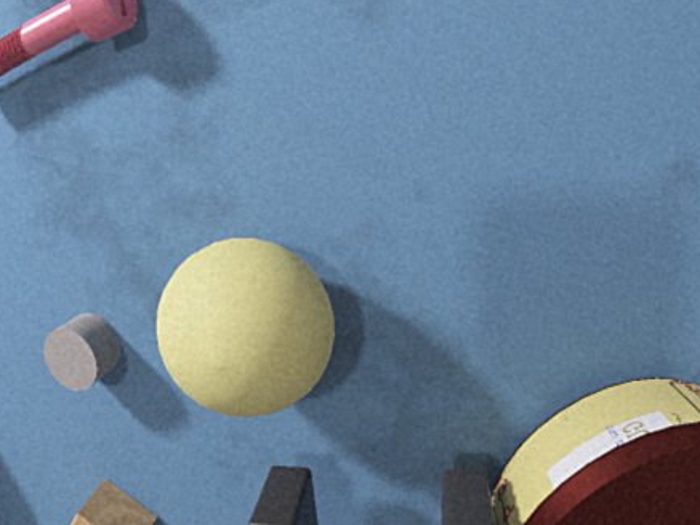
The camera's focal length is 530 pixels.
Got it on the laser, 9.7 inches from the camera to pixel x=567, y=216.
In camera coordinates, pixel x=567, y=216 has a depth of 9.7 inches.
